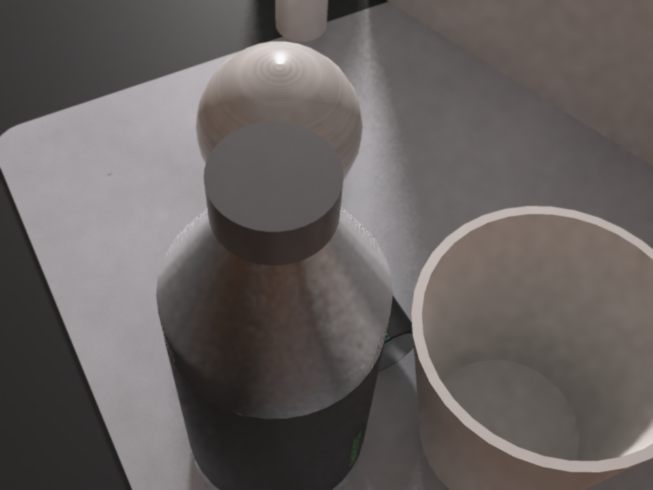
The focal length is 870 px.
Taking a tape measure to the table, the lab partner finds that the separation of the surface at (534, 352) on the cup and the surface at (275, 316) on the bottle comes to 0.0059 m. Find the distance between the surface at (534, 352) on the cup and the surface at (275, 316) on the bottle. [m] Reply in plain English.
I think there's been a mix-up: it looks like 0.153 m, not 0.0059 m.
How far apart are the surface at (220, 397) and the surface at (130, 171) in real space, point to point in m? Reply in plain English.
approx 0.184 m
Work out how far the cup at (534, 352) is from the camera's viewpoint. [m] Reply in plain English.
The depth is 0.322 m.
